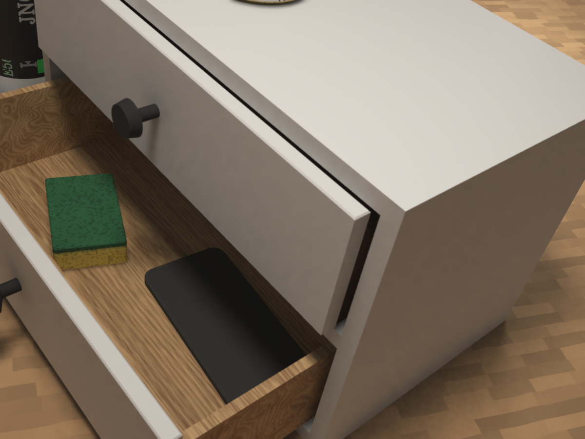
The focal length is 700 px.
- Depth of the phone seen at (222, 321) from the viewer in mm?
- 557 mm
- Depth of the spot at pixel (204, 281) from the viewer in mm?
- 585 mm
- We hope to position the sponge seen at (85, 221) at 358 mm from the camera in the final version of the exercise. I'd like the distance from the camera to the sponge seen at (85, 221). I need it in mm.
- 588 mm
